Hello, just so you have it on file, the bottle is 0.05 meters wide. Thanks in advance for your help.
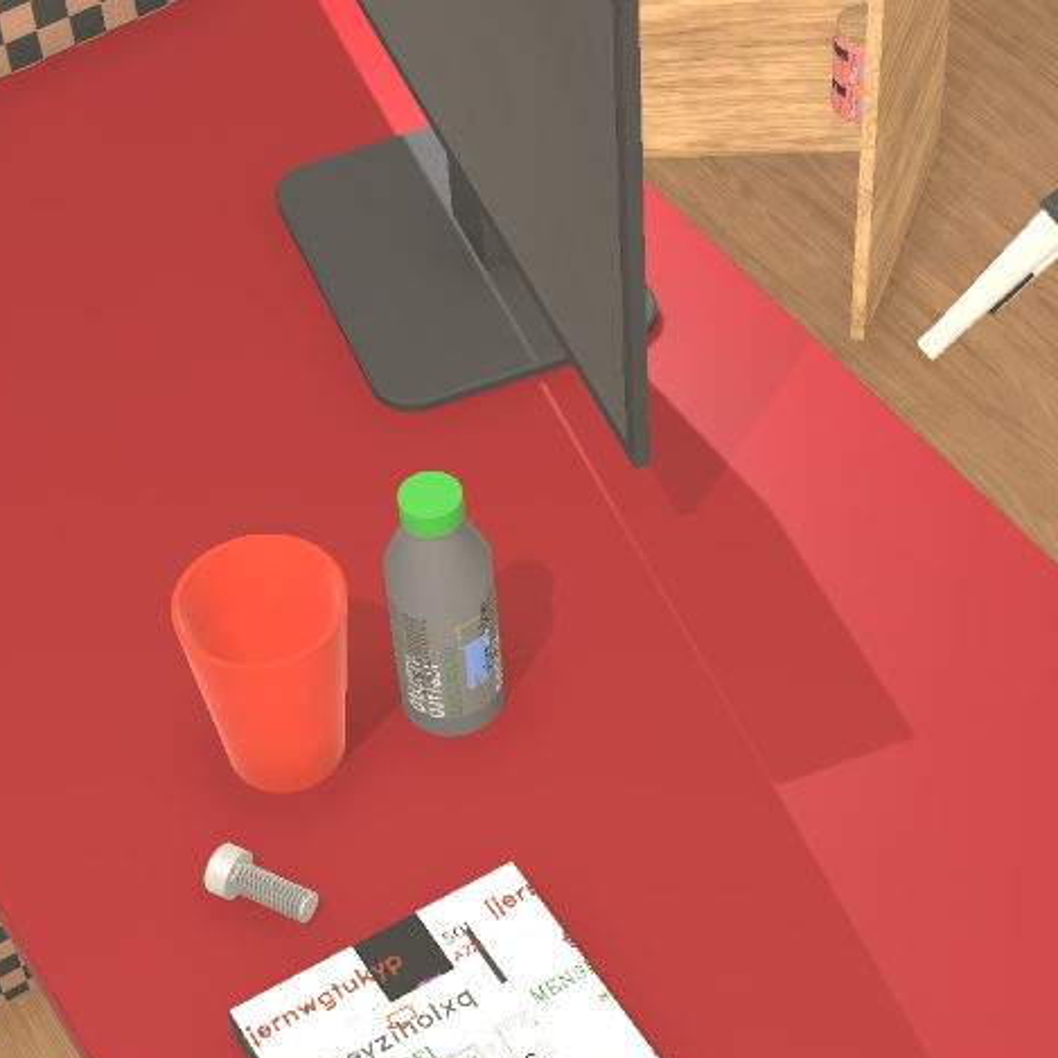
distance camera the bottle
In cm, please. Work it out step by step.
Real size ≈ 5.0 cm (given)
Edge pixels: (390, 609), (496, 597)
Size in the image = √((496 - 390)² + (609 - 597)²) = 107 px
Focal length ≈ 2690 px
Depth = focal length × real size / size in the image = 2690 × 5.0 / 107 = 125.7 cm
